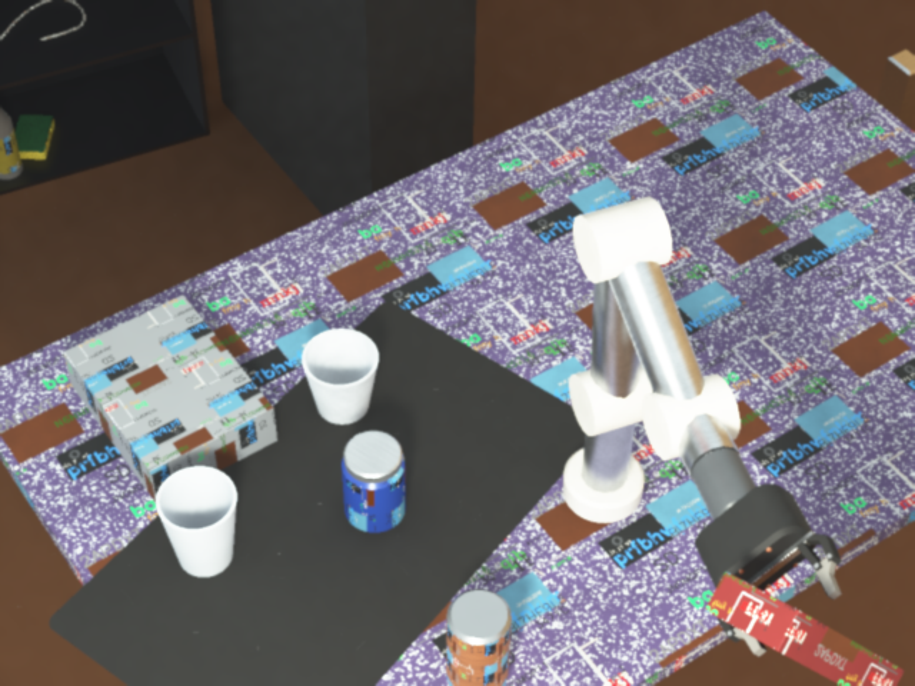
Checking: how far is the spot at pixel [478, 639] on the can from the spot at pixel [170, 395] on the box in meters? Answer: About 0.51 m.
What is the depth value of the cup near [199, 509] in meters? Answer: About 2.02 m.
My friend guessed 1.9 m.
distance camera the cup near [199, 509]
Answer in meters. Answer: About 2.02 m.
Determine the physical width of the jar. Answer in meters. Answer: About 0.07 m.
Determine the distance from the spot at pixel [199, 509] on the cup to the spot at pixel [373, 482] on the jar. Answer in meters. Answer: About 0.2 m.
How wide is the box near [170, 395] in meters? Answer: About 0.17 m.
